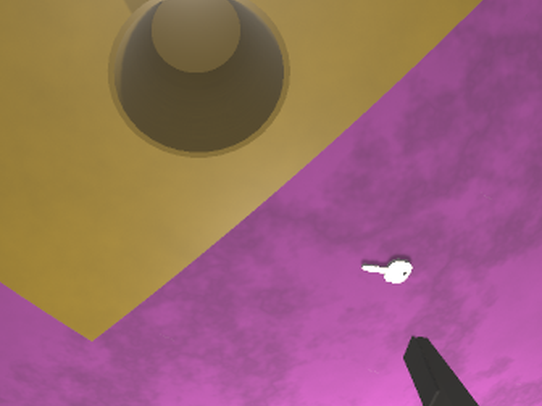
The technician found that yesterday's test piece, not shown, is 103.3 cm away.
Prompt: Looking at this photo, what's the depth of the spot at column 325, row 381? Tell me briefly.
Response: Somewhere near 51.4 cm.

